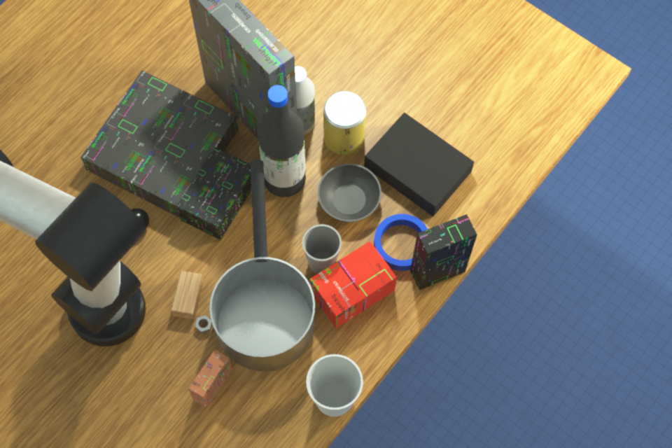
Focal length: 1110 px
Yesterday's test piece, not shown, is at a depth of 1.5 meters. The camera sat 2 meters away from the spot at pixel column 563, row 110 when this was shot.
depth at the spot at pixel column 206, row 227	1.87 meters
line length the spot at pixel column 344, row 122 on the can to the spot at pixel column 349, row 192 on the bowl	0.13 meters
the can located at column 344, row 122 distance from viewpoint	1.87 meters
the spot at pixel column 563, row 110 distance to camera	2 meters
